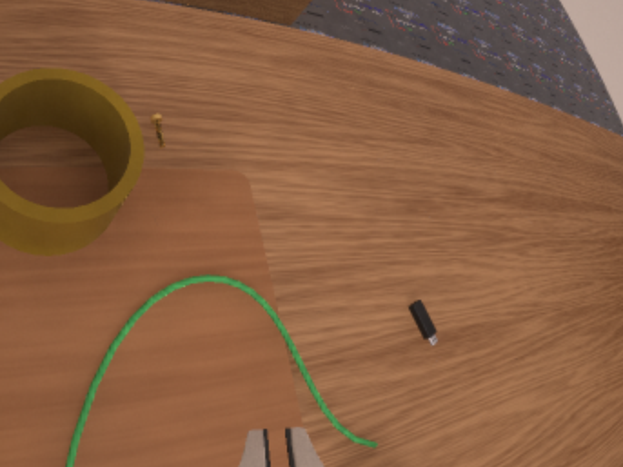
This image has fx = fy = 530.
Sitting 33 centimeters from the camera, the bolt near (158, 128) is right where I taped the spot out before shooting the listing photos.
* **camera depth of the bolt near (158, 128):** 33 centimeters
